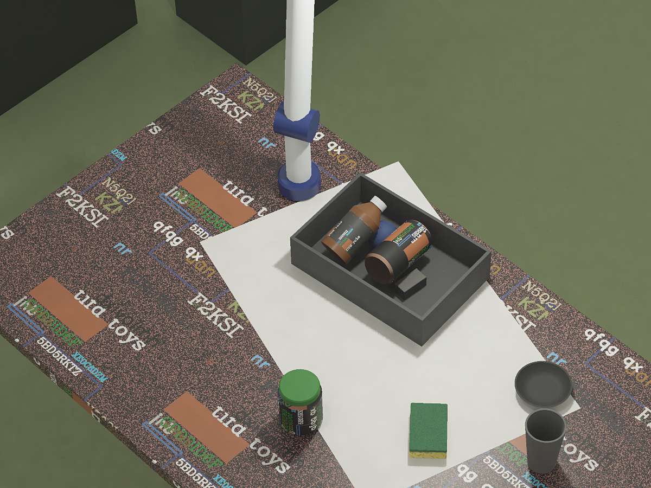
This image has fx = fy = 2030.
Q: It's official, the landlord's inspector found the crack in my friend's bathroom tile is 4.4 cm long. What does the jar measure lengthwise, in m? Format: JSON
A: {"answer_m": 0.11}
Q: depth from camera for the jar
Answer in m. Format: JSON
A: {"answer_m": 3.37}
